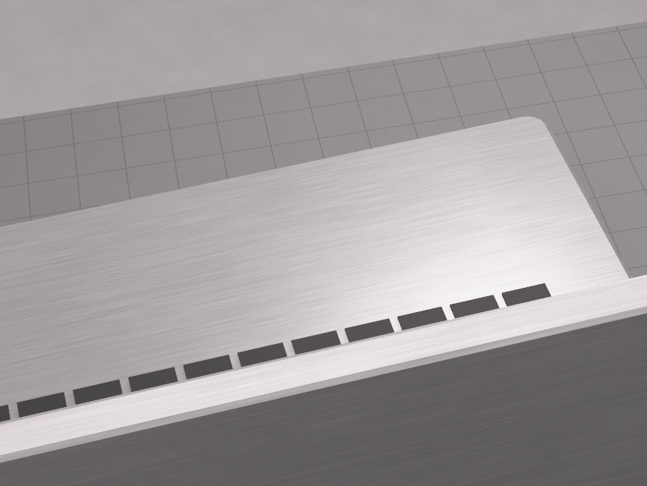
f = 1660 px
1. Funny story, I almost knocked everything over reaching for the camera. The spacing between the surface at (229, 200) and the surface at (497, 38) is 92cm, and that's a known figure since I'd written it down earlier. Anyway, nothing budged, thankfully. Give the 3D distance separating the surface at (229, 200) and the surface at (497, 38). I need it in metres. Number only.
0.92
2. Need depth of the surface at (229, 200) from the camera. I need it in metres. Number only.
0.455
